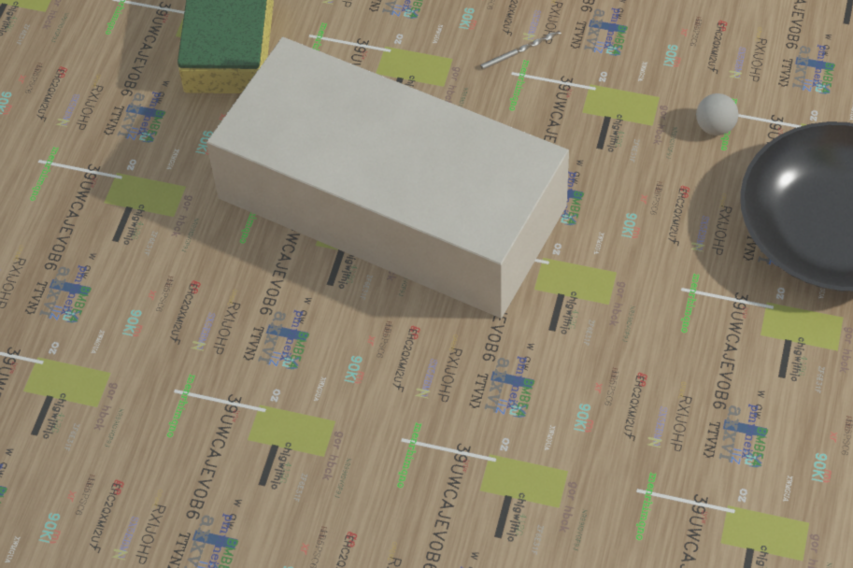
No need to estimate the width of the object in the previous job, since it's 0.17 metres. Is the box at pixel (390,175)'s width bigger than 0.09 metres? yes
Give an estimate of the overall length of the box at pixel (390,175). roughly 0.23 metres
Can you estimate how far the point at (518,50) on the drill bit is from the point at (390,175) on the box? roughly 0.19 metres
